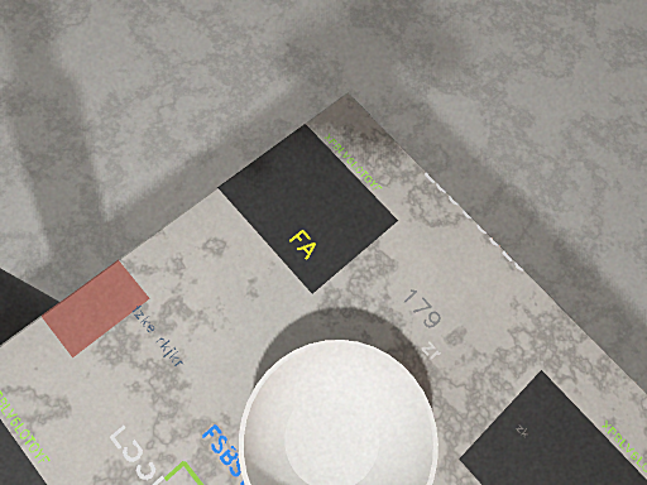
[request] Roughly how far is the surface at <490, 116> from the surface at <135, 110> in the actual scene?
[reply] approx 89.7cm
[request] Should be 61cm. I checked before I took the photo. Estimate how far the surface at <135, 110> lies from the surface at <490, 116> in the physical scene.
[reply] It comes to 61cm.
